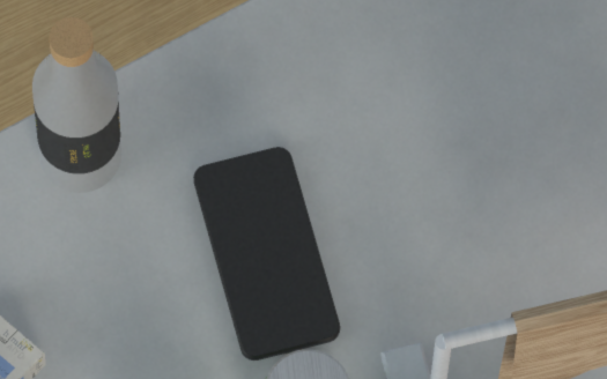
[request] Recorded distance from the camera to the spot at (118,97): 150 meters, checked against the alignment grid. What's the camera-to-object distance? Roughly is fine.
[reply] 150 meters can't be right. It looks like about 3.5 meters.
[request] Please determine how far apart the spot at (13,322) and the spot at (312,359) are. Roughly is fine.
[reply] Roughly 0.3 meters.
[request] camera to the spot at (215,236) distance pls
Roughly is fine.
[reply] Roughly 3.6 meters.
